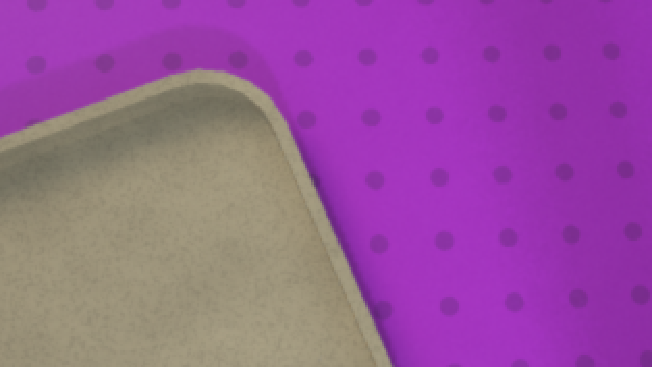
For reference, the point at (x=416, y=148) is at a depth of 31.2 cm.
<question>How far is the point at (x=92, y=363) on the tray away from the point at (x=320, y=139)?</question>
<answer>Straight line: 13.7 cm.</answer>
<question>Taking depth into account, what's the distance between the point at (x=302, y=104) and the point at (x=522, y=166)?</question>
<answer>Straight line: 10.6 cm.</answer>
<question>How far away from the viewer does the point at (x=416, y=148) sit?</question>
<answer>Using the given value, 31.2 cm.</answer>
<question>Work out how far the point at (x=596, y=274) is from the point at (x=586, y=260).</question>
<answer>It comes to 0.8 cm.</answer>
